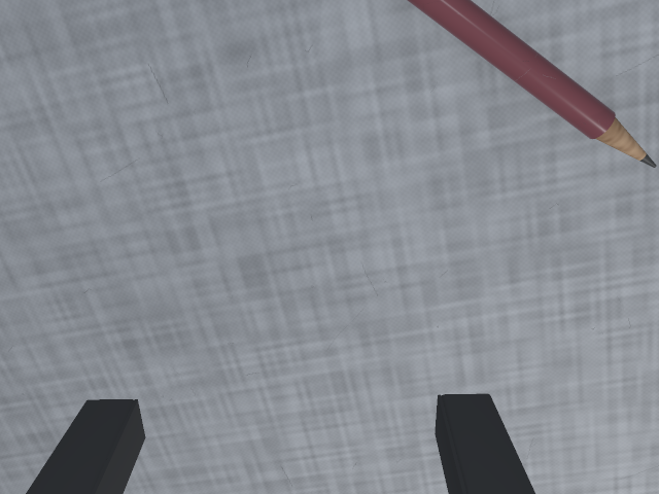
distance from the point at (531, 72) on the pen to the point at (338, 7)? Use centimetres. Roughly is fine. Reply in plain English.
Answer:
About 6 cm, straight-line.
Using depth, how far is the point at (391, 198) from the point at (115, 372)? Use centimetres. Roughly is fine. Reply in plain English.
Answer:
roughly 13 cm
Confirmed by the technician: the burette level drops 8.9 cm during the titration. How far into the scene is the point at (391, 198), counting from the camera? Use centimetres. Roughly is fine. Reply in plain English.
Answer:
Its depth is about 20 cm.
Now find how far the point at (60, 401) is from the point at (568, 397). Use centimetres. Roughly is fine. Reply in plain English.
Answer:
My estimate is 21 cm.
